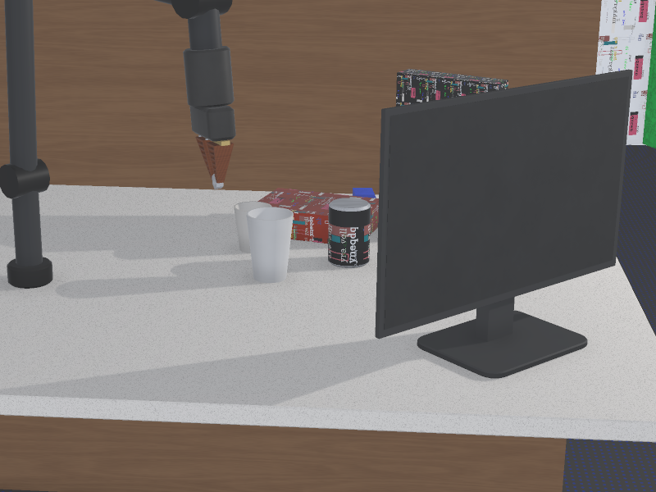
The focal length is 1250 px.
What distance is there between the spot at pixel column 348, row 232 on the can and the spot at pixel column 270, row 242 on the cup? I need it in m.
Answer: 0.16 m
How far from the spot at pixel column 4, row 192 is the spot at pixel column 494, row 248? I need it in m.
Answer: 0.81 m
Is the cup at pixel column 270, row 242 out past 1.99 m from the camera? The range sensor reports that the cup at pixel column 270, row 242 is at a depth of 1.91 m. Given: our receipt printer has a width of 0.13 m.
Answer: no
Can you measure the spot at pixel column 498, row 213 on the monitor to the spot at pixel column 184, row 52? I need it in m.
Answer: 0.45 m
